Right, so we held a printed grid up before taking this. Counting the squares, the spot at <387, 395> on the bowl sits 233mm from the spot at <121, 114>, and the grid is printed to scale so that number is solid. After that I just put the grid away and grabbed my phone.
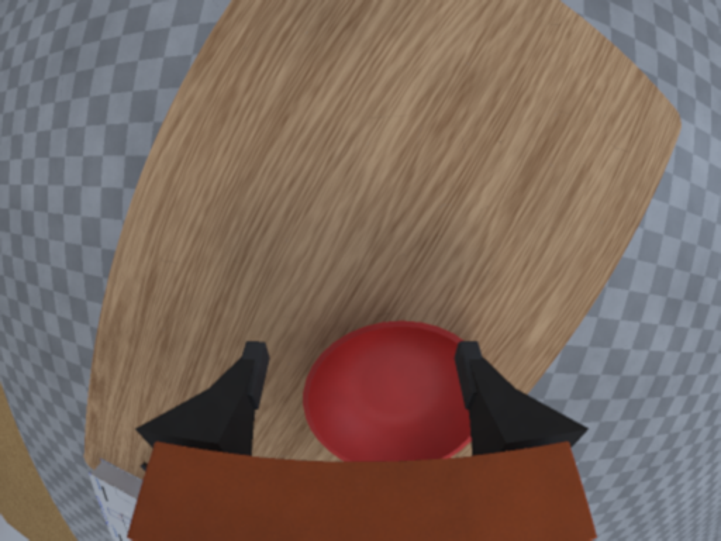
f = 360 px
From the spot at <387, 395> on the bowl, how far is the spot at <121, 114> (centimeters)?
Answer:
23.3 centimeters
